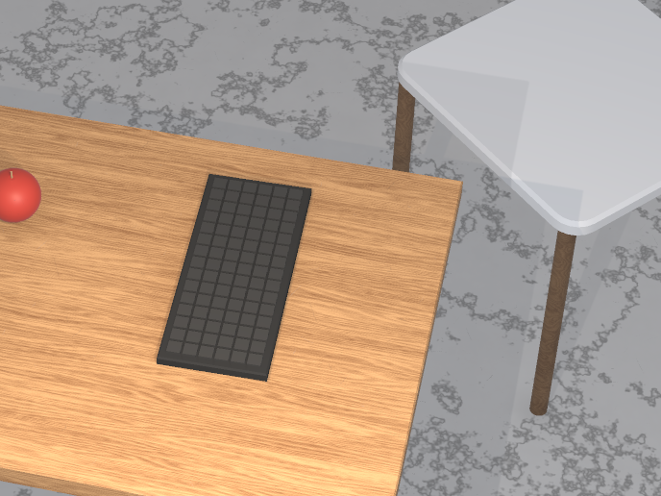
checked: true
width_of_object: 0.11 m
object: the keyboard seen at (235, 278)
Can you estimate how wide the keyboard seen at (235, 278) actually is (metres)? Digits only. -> 0.11
